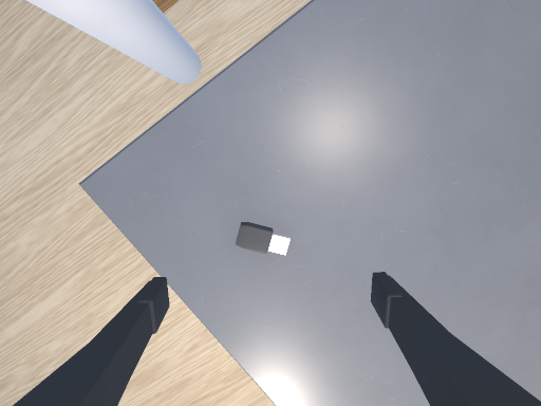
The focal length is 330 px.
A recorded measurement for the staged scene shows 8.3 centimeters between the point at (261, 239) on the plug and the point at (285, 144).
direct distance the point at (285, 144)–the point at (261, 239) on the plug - 8.3 centimeters
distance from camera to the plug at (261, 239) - 28.4 centimeters
